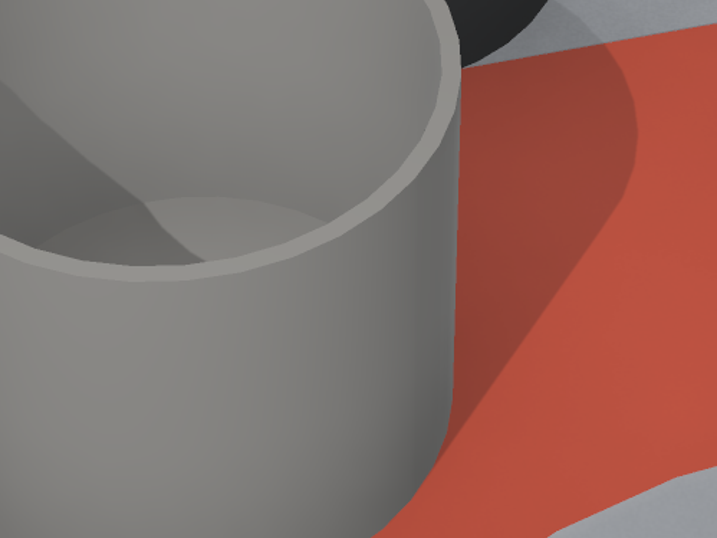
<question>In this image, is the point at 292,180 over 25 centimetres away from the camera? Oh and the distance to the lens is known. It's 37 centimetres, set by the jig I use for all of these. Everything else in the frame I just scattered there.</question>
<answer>yes</answer>
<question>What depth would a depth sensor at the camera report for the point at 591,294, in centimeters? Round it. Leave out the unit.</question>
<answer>37</answer>
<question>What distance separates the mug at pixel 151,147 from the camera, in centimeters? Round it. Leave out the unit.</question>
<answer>37</answer>
